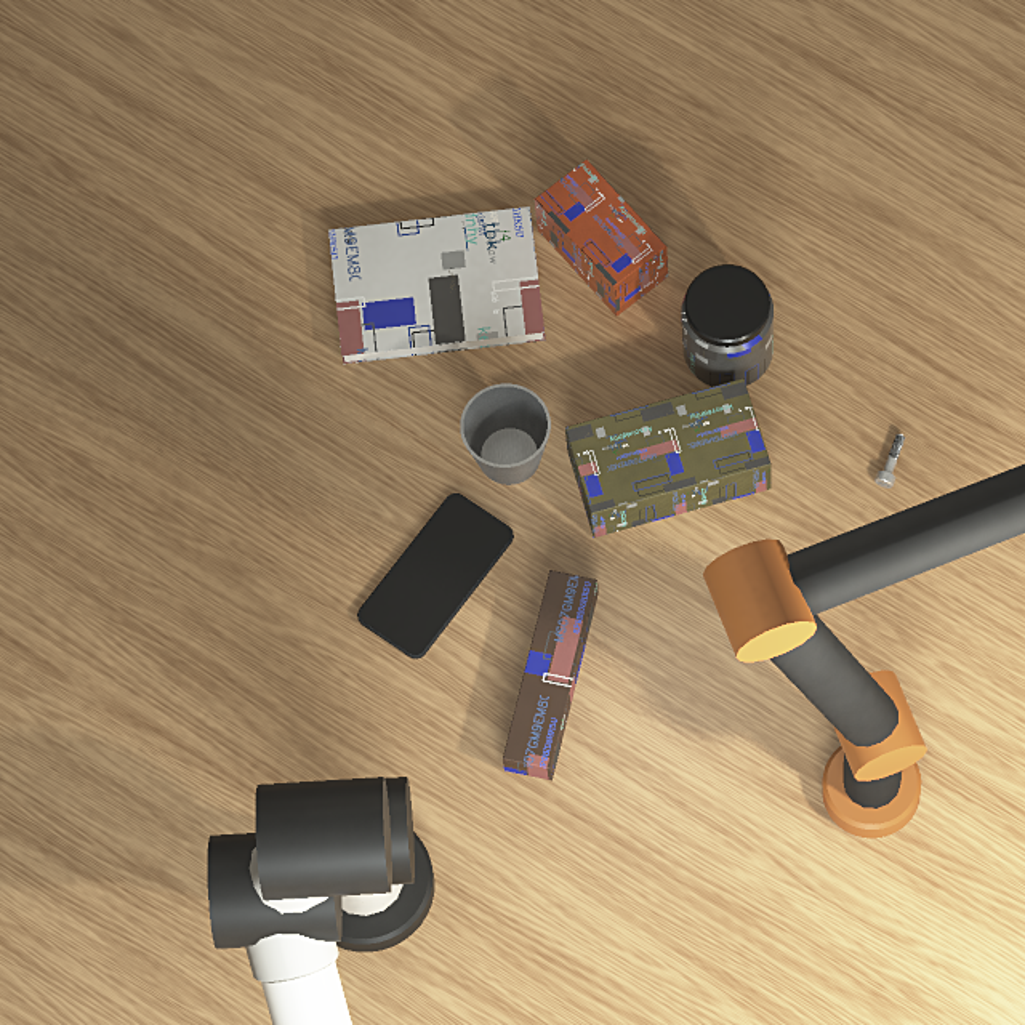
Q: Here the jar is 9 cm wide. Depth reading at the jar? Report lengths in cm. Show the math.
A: Physical size = 9.0 cm (given)
Edge pixels: (683, 325), (772, 325)
Size in pixels = 772 - 683 = 89 px
Focal length ~ 4870 px
Depth = focal length * physical size / size in pixels = 4870 * 9.0 / 89 = 492.5 cm
